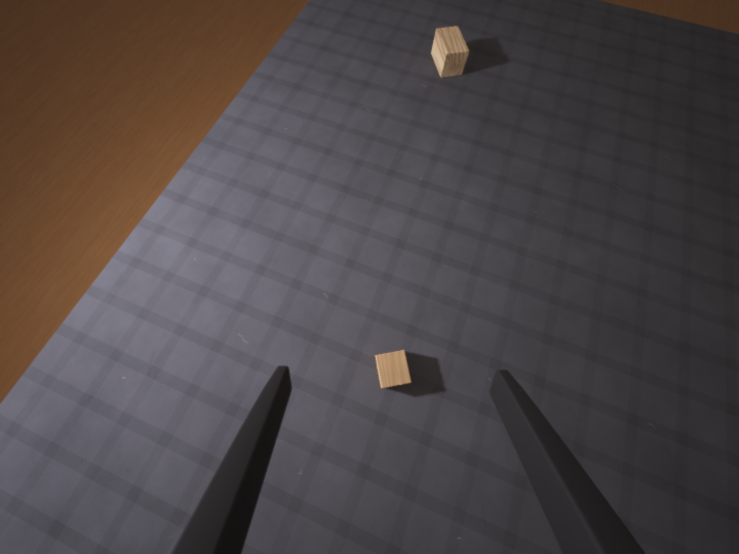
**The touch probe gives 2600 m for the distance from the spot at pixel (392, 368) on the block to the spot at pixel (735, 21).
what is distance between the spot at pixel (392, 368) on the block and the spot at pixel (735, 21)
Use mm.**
That 2600 m doesn't fit this picture. I'd estimate 2577 mm.

